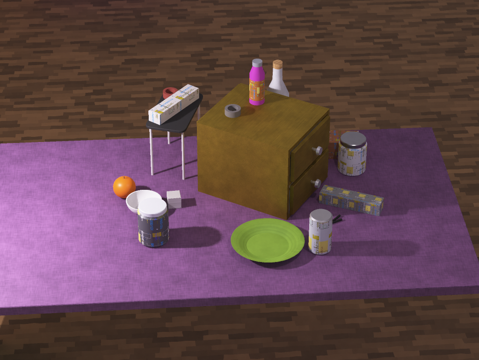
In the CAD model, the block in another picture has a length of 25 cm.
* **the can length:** 13 cm
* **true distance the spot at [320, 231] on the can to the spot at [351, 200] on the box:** 25 cm
